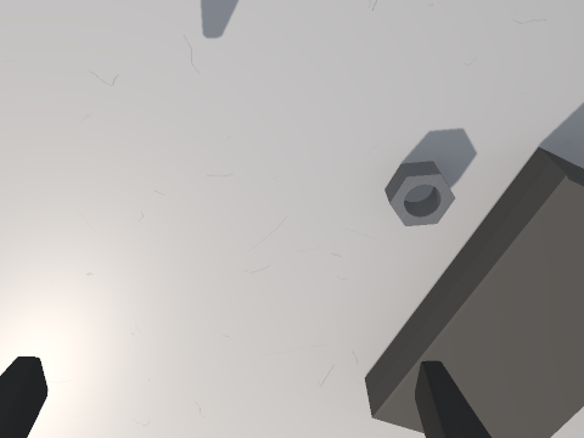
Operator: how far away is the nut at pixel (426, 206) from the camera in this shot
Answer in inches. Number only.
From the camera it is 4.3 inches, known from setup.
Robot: 4.3
